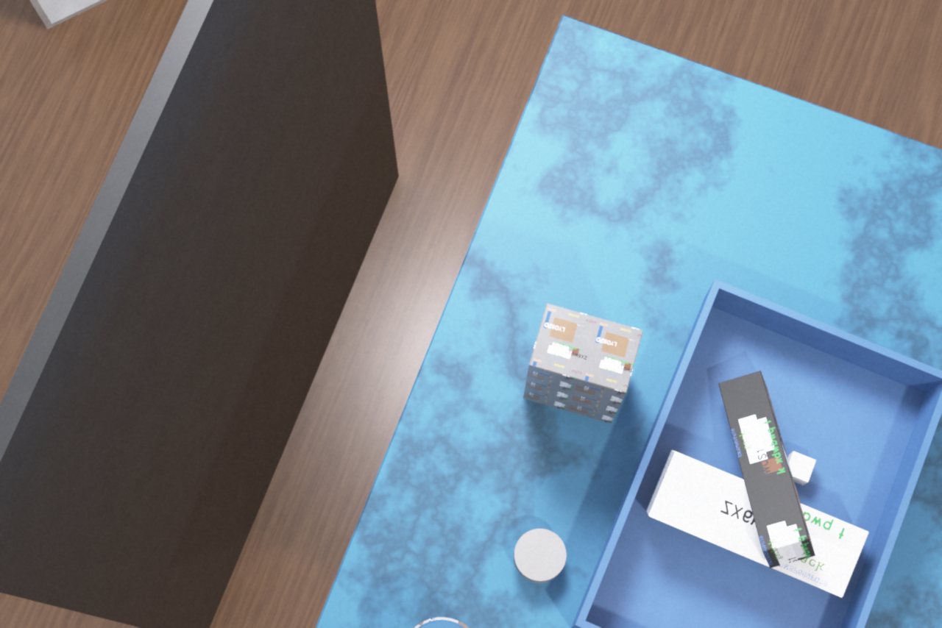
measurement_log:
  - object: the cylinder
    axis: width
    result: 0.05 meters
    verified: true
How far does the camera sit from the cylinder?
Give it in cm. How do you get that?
Real span ≈ 5.0 cm (as stated)
Opposite edges: (514, 555), (565, 555)
Span in pixels = 565 - 514 = 51 px
Focal length ≈ 1600 px
Distance from the camera = focal length · real span / span in pixels = 1600 · 5.0 / 51 = 156.9 cm
